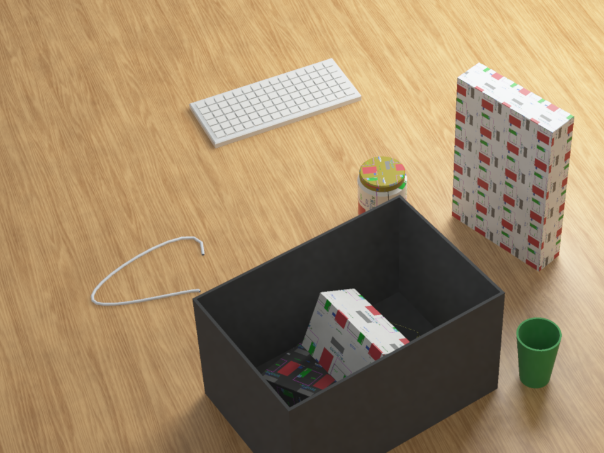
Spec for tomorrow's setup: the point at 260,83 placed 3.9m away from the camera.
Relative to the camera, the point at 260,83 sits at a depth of 2.9m.
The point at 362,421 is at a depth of 2.2m.
